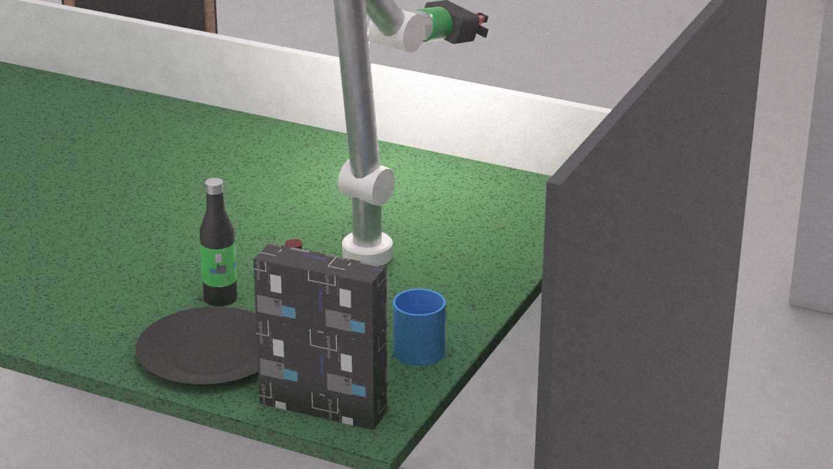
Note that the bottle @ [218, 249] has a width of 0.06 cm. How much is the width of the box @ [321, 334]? Approx. 0.21 meters.
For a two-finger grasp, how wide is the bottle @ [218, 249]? 0.06 cm can't be right. It looks like about 0.06 meters.
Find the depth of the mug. Approx. 2.92 meters.
